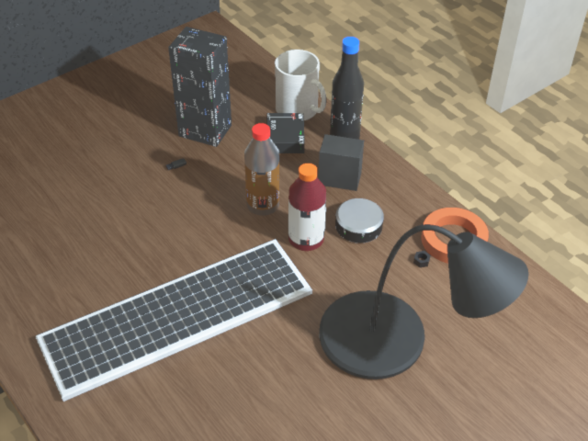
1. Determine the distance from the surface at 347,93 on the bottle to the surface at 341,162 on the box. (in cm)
approximately 13 cm
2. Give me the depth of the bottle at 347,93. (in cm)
approximately 164 cm
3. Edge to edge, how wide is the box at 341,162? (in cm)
approximately 8 cm
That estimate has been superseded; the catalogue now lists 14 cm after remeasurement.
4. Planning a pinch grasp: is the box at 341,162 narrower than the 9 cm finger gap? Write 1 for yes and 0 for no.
0
